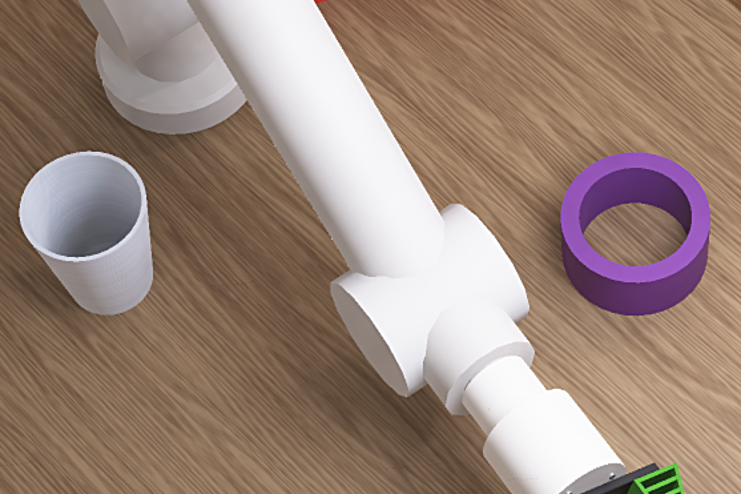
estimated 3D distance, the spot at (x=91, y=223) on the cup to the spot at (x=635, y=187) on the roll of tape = 1.2ft
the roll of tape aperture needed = 0.3ft
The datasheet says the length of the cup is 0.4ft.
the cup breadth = 0.3ft
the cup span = 0.4ft
